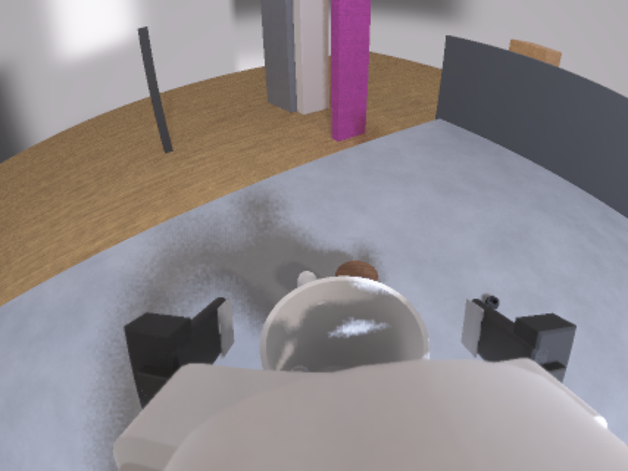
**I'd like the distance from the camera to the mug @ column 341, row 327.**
201 millimetres

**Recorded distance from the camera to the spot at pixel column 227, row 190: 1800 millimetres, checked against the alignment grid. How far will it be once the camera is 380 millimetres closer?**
1420 millimetres

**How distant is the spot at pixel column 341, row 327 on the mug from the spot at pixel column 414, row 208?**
247 millimetres

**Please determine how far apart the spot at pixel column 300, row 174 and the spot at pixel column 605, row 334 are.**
458 millimetres

